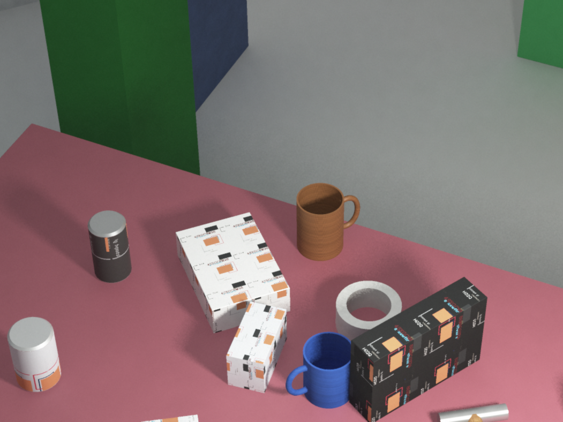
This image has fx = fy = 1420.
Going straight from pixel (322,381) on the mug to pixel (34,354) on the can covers 0.5 m.
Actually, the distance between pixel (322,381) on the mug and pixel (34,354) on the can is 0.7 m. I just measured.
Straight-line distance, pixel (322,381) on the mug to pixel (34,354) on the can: 0.7 m.
